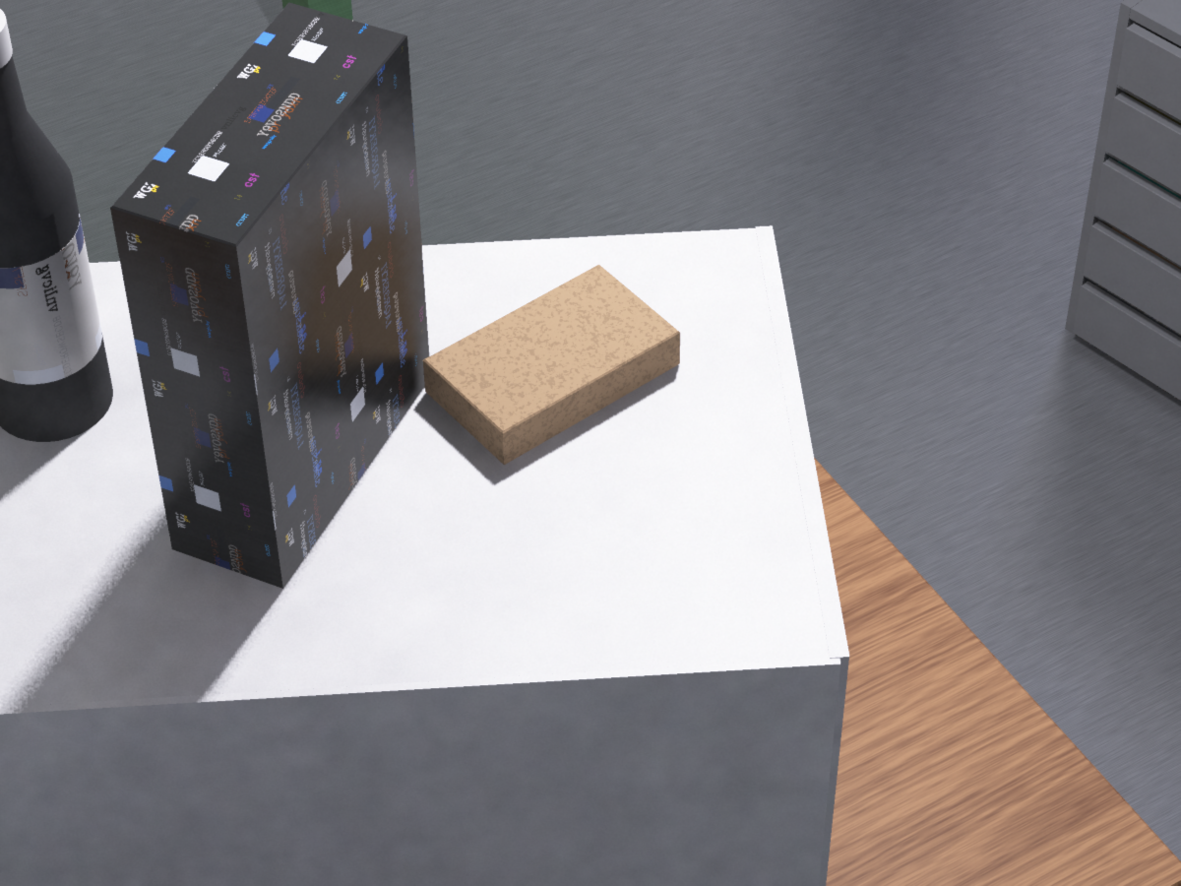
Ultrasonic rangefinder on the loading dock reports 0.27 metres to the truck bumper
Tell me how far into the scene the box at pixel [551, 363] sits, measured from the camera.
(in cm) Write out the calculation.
True span ≈ 11.4 cm
Endpoints: (453, 418), (648, 306)
Apparent span = sqrt((648 - 453)^2 + (418 - 306)^2) = 225 px
Focal length ≈ 2640 px
Depth = focal length * true span / apparent span = 2640 * 11.4 / 225 = 133.8 cm
